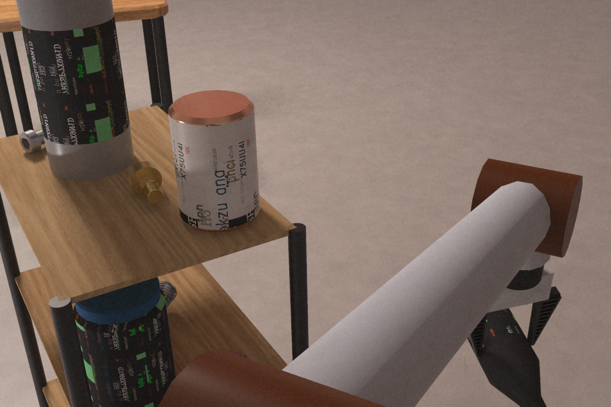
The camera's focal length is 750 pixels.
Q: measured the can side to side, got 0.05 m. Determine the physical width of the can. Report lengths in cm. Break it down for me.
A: Physical size = 5.0 cm (given)
So the width is 5.0 cm.
